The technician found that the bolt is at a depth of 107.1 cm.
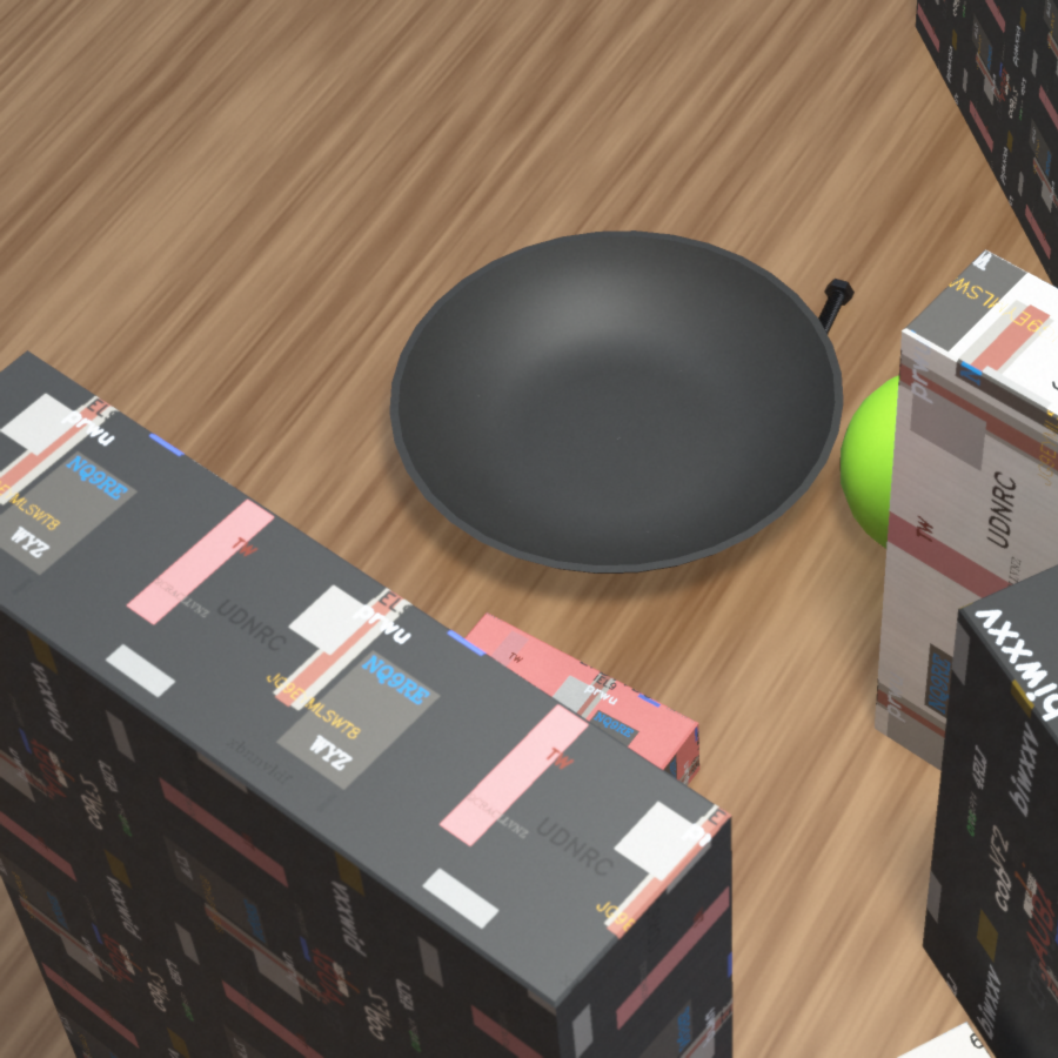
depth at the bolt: 107.1 cm
